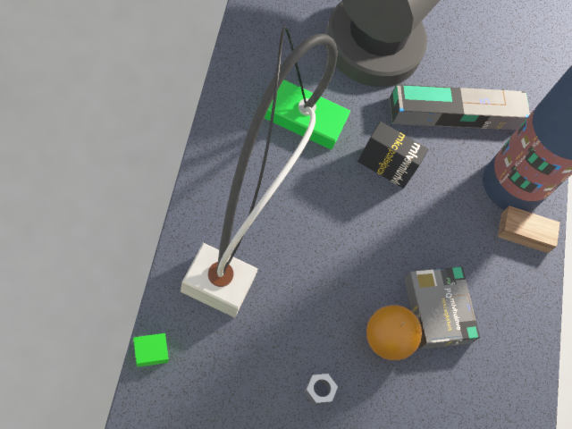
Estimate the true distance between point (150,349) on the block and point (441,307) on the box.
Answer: 353 mm
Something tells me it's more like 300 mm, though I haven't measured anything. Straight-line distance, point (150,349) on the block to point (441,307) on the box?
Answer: 353 mm
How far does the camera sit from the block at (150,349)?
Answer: 928 mm
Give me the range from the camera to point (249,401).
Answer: 940 mm
